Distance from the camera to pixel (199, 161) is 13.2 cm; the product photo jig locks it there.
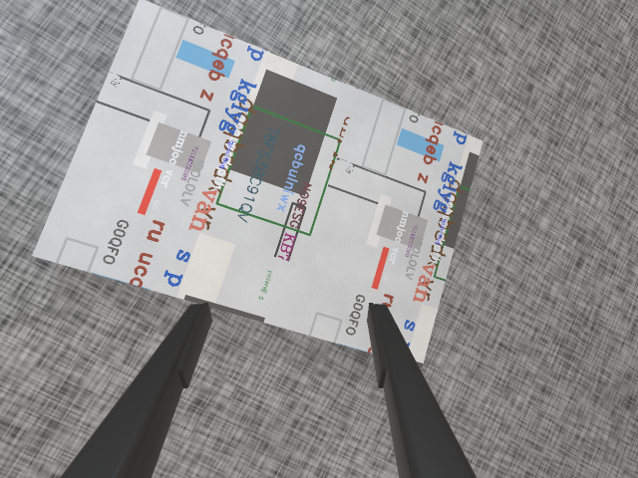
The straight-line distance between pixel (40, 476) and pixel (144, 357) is 5.8 cm.
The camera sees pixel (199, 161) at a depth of 13.2 cm.
